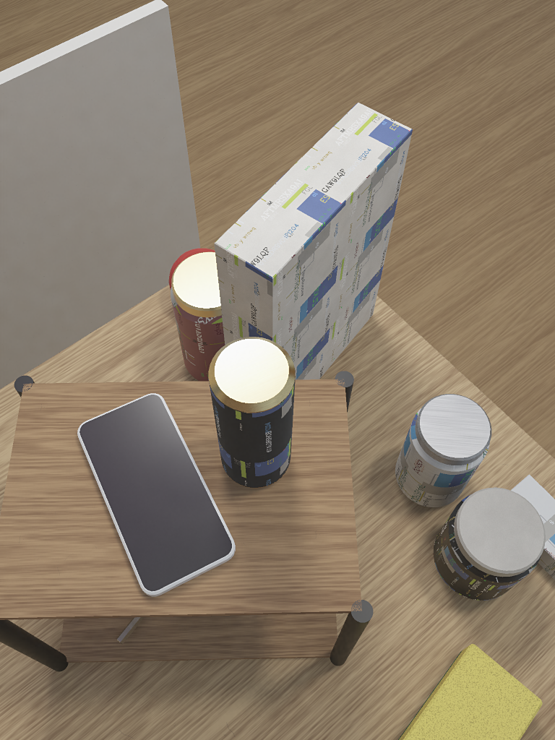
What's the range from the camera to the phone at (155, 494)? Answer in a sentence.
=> In camera coordinates, the phone at (155, 494) has a depth of 52.8 cm.
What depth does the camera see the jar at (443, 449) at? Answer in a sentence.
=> The camera depth at the jar at (443, 449) is 64.8 cm.
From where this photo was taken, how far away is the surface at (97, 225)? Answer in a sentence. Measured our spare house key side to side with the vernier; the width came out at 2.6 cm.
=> Measured from the camera, the surface at (97, 225) is 111.1 cm away.
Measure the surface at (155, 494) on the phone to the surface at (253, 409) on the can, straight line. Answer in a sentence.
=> The surface at (155, 494) on the phone and the surface at (253, 409) on the can are 14.4 cm apart.
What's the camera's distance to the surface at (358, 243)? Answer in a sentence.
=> The camera sees the surface at (358, 243) at a depth of 67 cm.
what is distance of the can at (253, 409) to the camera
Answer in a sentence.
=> The distance from the camera to the can at (253, 409) is 42.6 cm.
